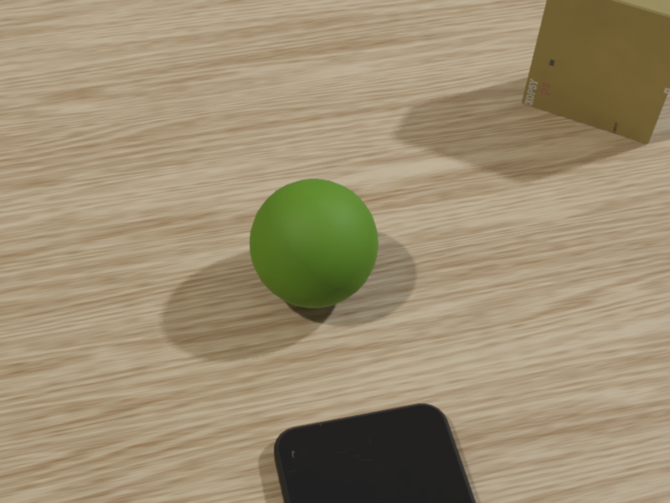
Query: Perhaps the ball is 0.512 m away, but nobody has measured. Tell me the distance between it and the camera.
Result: 0.418 m
